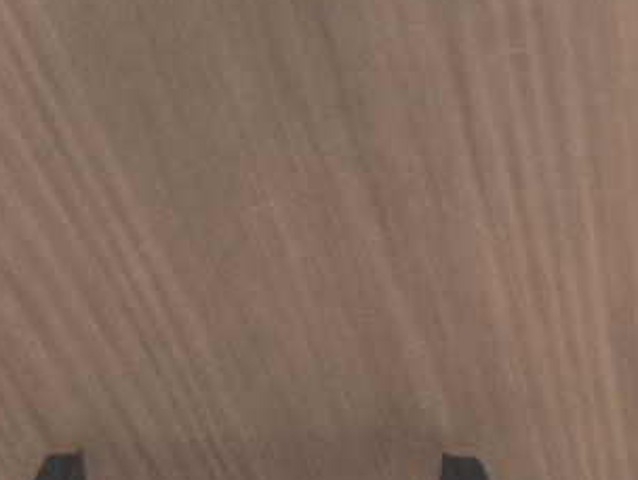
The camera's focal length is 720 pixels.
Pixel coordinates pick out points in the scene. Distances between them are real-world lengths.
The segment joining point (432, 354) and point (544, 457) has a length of 3.6cm.
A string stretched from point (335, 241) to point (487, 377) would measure 4.2cm.
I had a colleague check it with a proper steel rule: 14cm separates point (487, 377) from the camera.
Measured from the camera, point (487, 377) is 14cm away.
